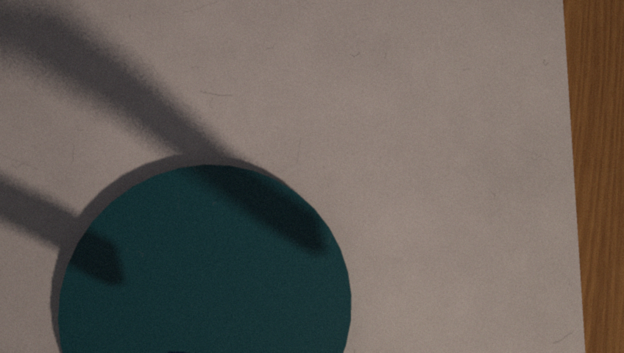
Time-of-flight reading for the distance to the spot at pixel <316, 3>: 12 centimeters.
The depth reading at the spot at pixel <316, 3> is 12 centimeters.
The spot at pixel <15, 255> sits 11 centimeters from the camera.
